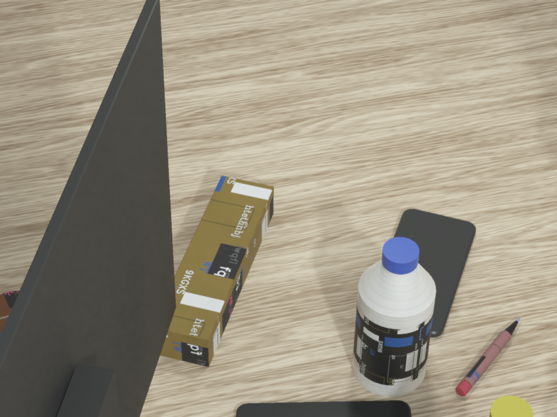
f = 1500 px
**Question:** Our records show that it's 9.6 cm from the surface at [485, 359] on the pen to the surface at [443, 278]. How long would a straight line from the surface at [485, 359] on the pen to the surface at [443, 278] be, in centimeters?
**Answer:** 9.6 cm

